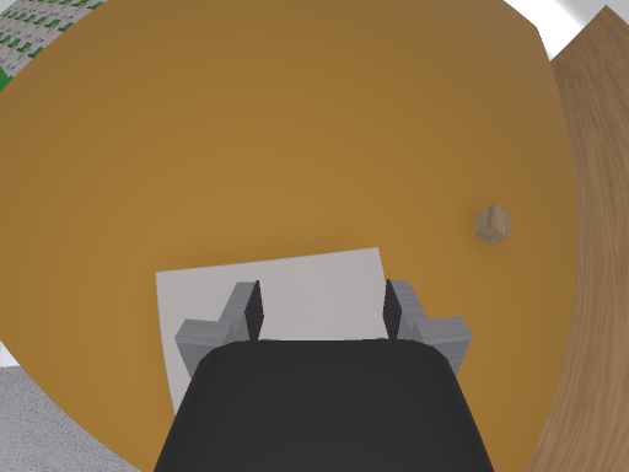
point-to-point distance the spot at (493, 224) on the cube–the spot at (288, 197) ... 0.206 m
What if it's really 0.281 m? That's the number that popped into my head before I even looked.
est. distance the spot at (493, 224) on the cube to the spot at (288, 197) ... 0.206 m
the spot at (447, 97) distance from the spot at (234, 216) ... 0.328 m
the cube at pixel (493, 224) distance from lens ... 0.255 m
